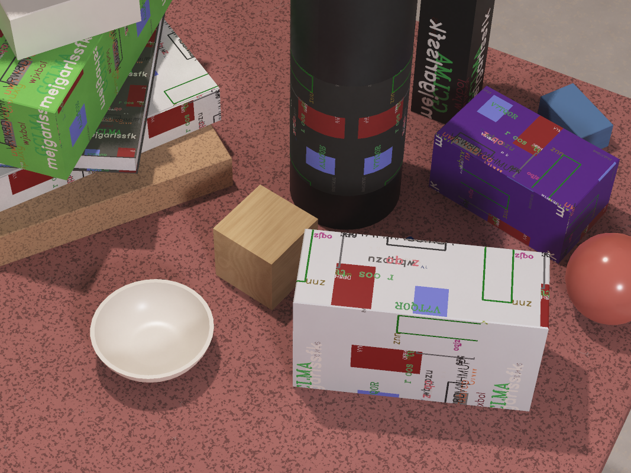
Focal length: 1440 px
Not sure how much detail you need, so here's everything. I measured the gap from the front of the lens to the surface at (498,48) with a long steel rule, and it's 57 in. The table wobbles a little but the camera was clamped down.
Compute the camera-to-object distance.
57 in

